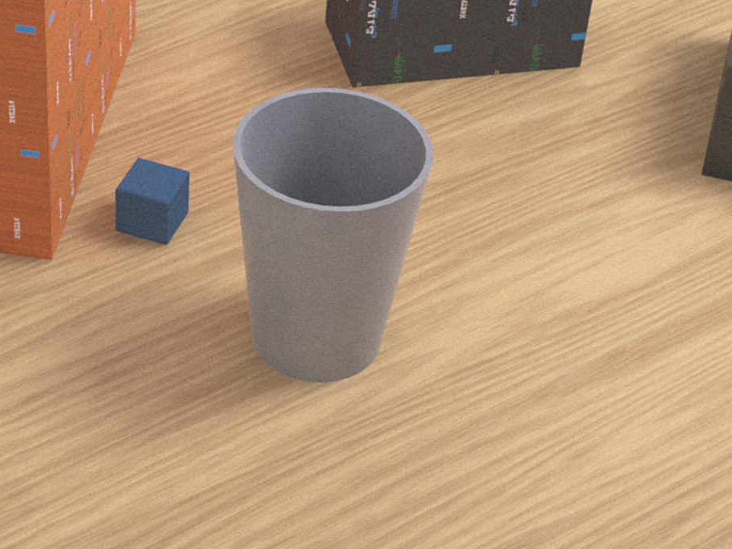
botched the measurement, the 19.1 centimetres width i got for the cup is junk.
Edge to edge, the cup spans 7.3 centimetres.
